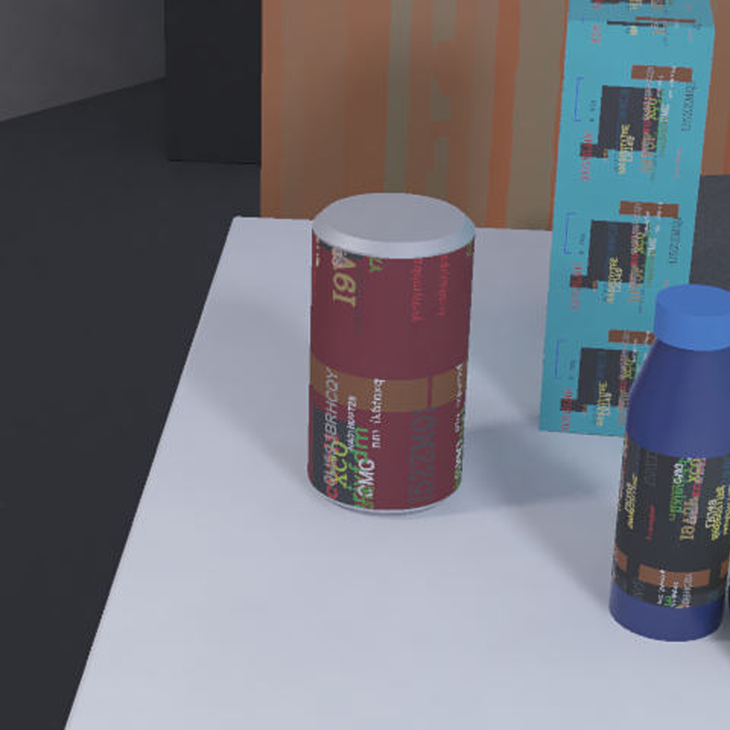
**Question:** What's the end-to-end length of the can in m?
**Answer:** It's 0.133 m long.

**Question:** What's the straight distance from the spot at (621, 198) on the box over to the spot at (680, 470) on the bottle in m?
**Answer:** Approximately 0.176 m.

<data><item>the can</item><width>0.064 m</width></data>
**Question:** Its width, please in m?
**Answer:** You said it's 0.064 m.

